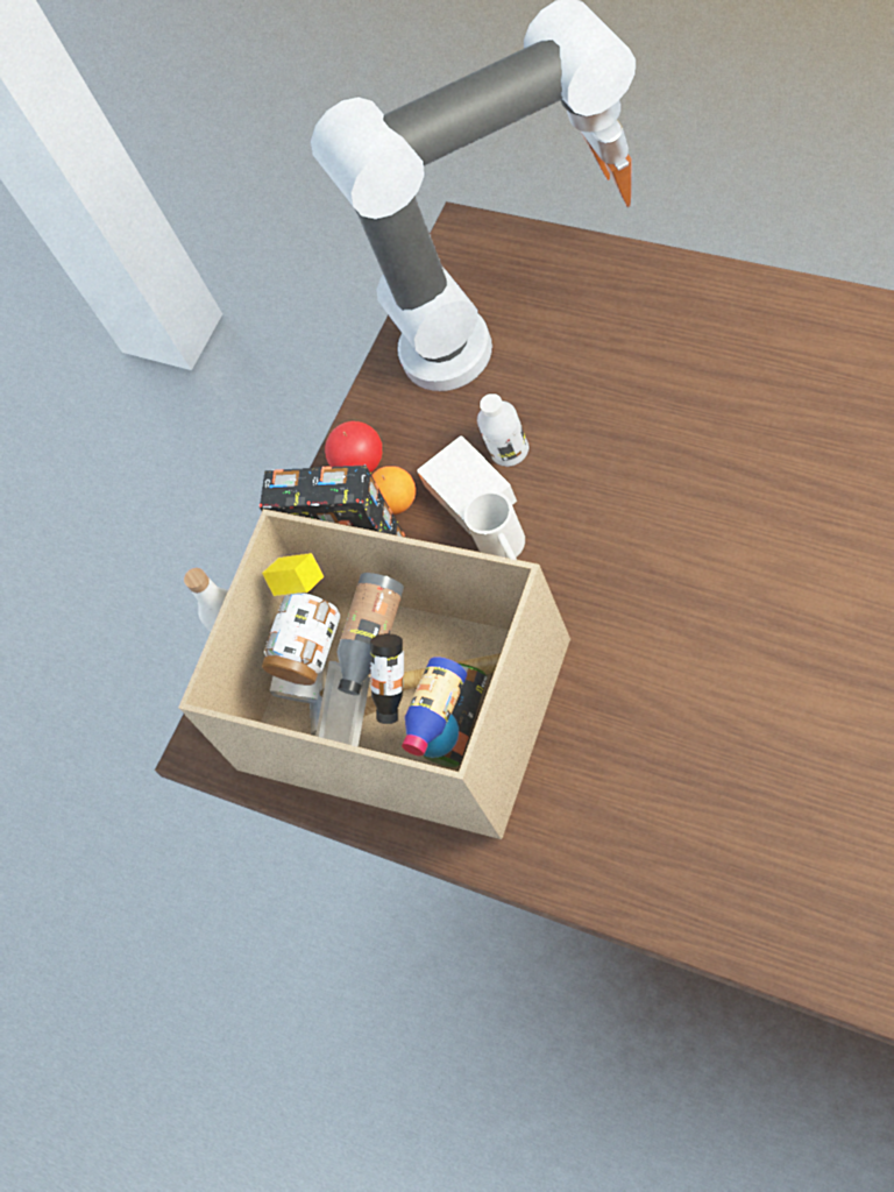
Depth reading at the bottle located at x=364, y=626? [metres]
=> ~2.32 m
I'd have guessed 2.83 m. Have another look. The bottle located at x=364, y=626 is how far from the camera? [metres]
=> ~2.32 m
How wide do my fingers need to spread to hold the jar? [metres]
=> ~0.08 m
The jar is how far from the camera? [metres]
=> ~2.32 m
